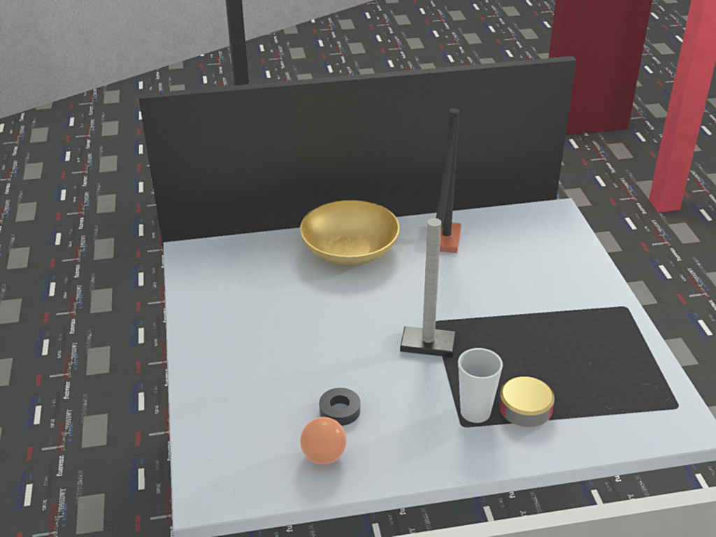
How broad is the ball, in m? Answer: 0.07 metres
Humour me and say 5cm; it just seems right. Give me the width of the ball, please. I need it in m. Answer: 0.07 metres
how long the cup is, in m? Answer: 0.12 metres
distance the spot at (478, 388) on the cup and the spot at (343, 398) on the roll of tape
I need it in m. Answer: 0.23 metres
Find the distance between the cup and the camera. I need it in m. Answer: 1.46 metres
